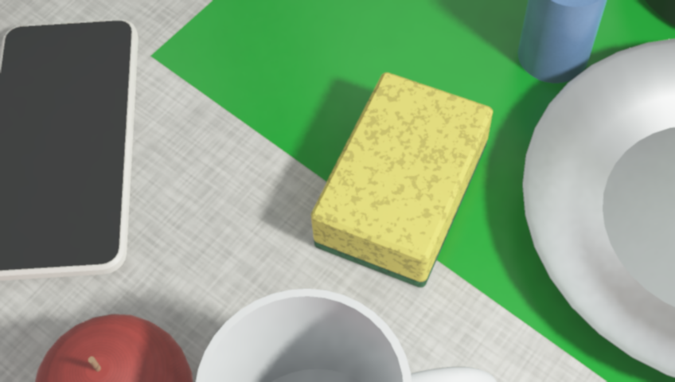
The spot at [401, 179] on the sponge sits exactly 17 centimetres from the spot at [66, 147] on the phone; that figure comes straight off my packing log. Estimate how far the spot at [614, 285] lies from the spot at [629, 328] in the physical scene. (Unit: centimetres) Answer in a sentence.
Going straight from the spot at [629, 328] to the spot at [614, 285] covers 2.5 centimetres.
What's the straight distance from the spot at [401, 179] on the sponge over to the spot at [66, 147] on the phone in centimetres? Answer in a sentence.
The straight-line distance between the spot at [401, 179] on the sponge and the spot at [66, 147] on the phone is 17 centimetres.
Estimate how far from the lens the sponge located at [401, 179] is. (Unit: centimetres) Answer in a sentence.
The depth of the sponge located at [401, 179] is 46 centimetres.
